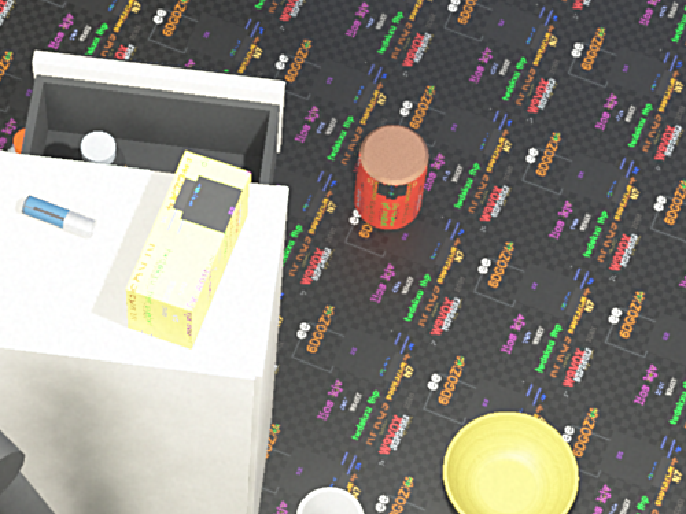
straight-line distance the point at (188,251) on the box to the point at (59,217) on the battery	0.5 feet
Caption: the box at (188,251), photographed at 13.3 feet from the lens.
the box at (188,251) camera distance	13.3 feet
